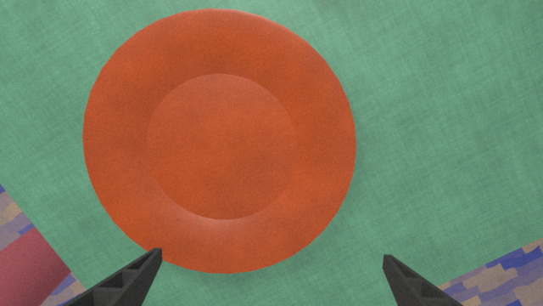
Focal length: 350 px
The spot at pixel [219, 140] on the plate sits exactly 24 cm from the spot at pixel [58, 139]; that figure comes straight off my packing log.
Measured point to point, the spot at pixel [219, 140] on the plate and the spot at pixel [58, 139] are 24 cm apart.
